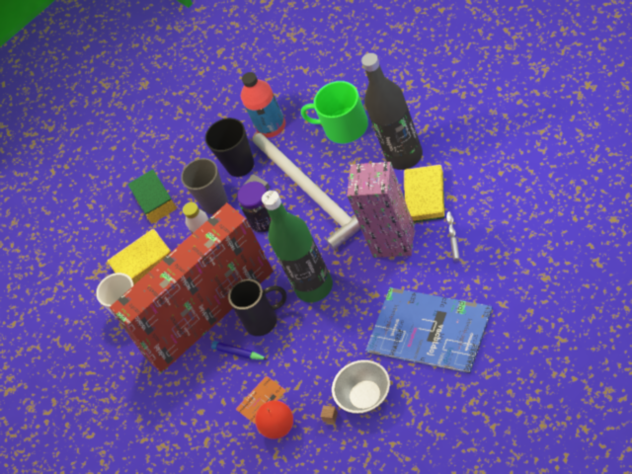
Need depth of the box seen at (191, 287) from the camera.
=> Approx. 3.02 m.
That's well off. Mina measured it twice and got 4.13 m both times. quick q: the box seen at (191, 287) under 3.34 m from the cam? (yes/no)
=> No.
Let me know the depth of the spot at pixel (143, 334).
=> Approx. 4.1 m.
